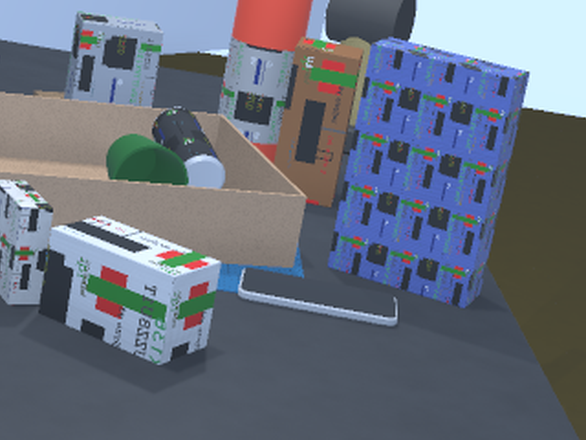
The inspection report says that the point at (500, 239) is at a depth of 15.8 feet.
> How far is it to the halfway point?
7.9 feet.
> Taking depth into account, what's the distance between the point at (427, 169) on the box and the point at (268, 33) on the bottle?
~1.4 feet.
